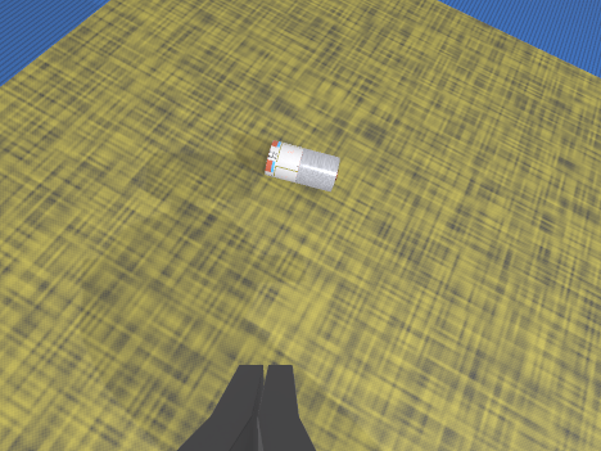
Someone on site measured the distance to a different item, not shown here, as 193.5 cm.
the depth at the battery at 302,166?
It's about 29.2 cm away.
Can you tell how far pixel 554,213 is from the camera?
Its depth is about 33.2 cm.
